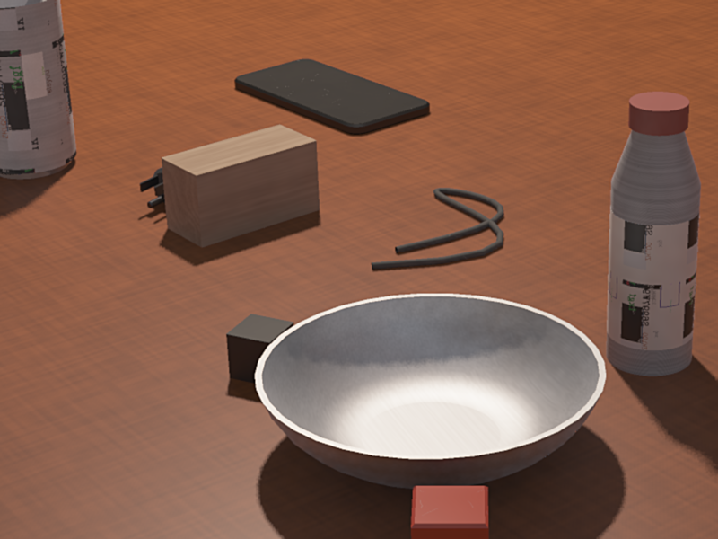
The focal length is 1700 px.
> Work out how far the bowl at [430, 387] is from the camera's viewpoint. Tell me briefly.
Seen from the camera, the bowl at [430, 387] lies at a depth of 34.7 inches.
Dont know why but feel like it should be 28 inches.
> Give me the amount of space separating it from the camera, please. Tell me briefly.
Relative to the camera, the bowl at [430, 387] sits at a depth of 34.7 inches.
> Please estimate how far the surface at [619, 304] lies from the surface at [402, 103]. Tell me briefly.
Going straight from the surface at [619, 304] to the surface at [402, 103] covers 17 inches.
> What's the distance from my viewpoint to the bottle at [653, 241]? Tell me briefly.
Relative to the camera, the bottle at [653, 241] sits at a depth of 34 inches.
